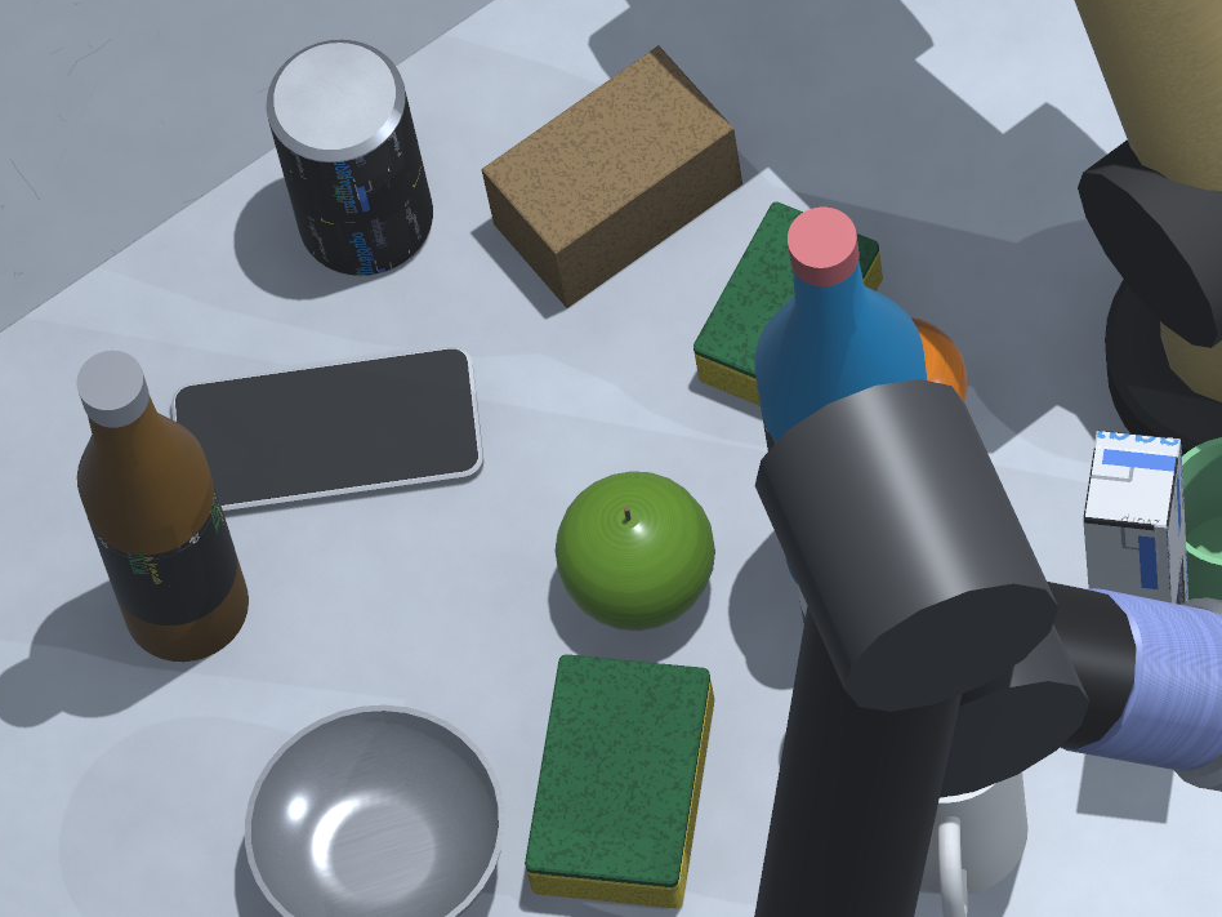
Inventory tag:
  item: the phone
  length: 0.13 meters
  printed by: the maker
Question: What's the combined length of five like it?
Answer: 0.65 meters

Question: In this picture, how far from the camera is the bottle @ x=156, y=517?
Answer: 3.14 meters

